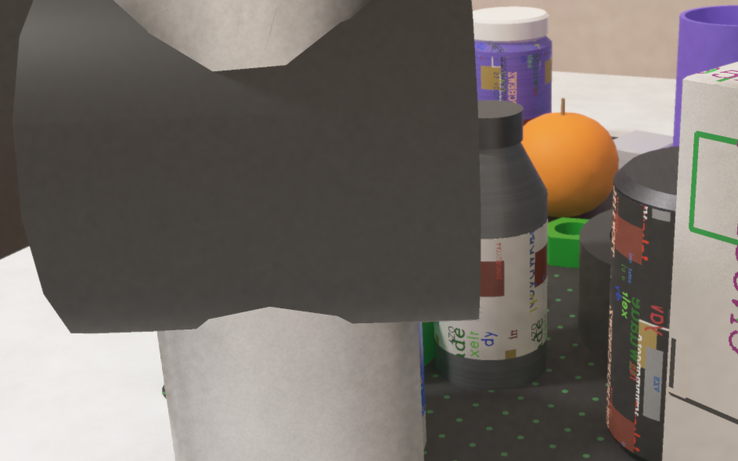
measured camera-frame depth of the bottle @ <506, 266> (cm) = 45
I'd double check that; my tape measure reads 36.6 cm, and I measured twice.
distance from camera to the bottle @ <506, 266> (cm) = 36.6
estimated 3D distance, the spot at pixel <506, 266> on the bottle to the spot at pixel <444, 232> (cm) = 18.5
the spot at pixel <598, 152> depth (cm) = 51.6
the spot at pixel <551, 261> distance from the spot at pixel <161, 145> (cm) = 32.5
